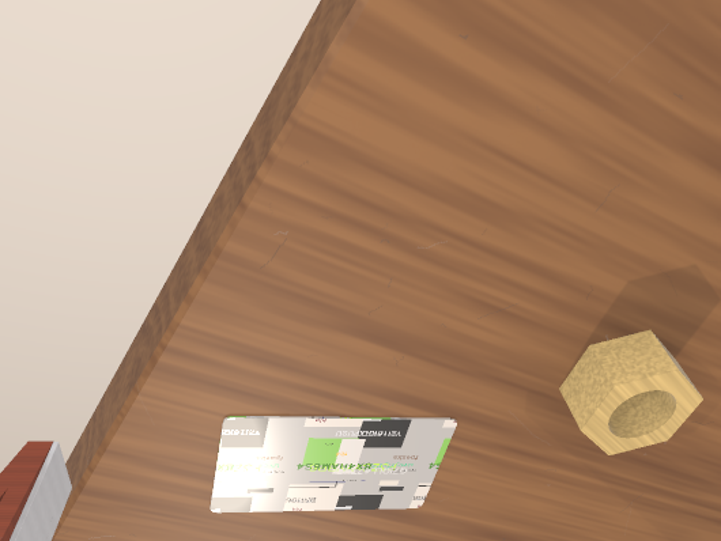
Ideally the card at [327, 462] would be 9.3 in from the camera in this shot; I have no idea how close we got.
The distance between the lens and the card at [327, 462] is 11 in.
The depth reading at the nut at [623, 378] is 9.9 in.
